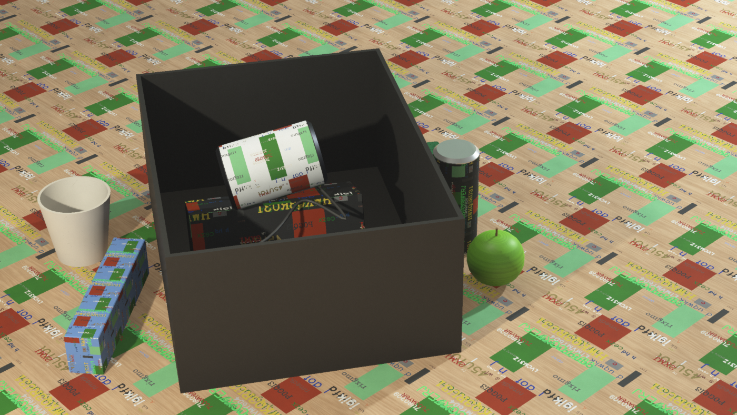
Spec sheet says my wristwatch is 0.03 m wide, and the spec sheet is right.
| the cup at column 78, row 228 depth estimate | 1.6 m. |
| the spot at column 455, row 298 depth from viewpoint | 1.45 m. |
